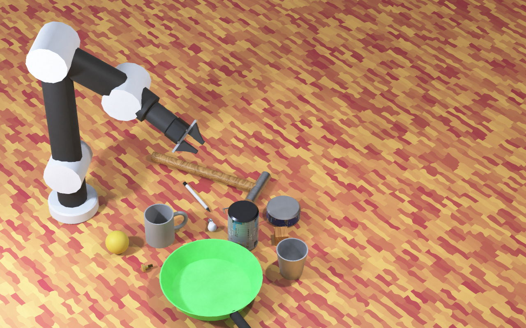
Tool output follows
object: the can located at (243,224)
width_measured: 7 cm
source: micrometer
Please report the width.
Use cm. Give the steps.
Real span = 7.0 cm, as given
So the width is 7.0 cm.
